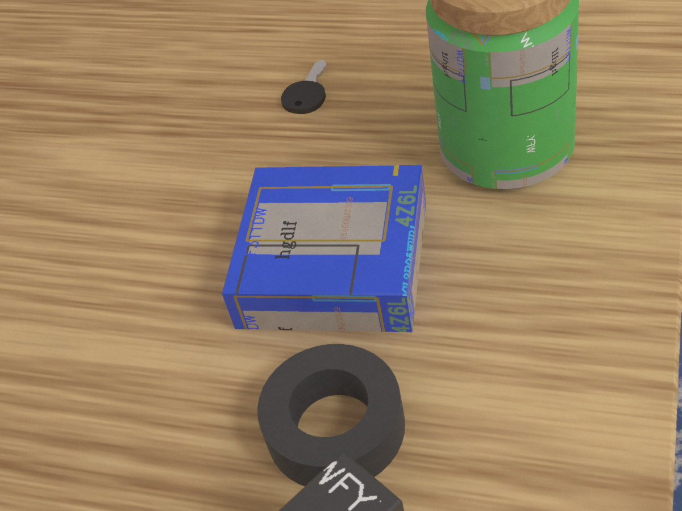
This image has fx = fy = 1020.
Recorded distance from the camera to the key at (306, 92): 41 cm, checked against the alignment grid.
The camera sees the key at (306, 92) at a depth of 41 cm.
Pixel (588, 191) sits 35.5 cm from the camera.
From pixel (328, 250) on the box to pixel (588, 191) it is 9.6 cm.
